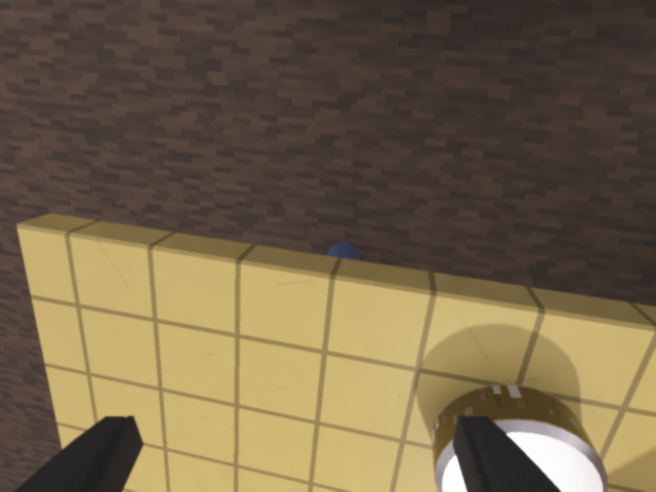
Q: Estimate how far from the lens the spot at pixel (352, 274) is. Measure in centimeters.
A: 22.7 cm
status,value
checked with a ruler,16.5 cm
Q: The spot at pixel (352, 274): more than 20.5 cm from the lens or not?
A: Nope
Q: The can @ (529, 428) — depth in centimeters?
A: 14.1 cm
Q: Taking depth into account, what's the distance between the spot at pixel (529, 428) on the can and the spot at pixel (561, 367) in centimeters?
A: 3.1 cm
